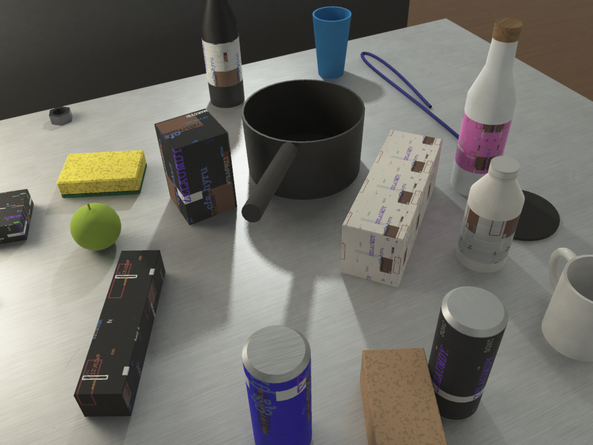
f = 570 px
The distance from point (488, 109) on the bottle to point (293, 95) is 29.6 centimetres.
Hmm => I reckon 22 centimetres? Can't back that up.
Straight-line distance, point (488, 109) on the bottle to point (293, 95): 29.6 centimetres.
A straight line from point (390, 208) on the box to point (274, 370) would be 28.6 centimetres long.
